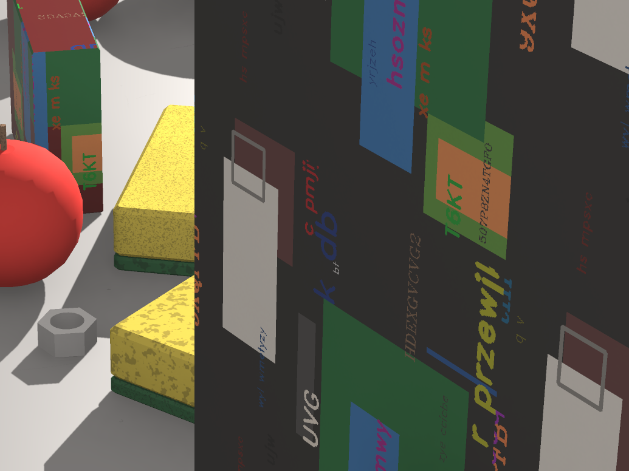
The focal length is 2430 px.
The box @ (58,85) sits 97.6 centimetres from the camera.
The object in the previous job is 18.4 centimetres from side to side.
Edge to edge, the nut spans 2.2 centimetres.
